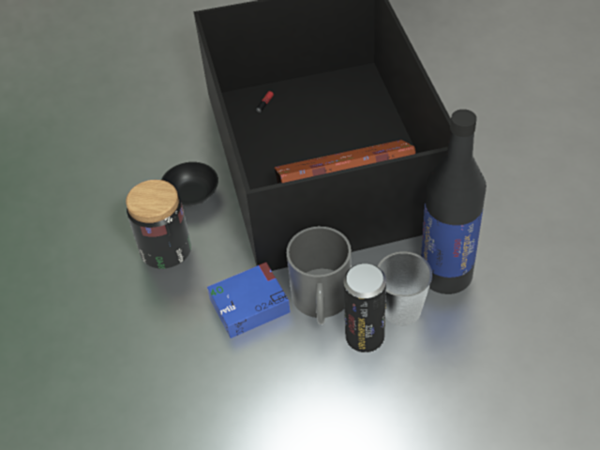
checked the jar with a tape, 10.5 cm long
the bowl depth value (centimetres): 112.3
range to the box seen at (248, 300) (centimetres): 97.9
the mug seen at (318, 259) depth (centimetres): 102.1
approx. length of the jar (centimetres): 10.5
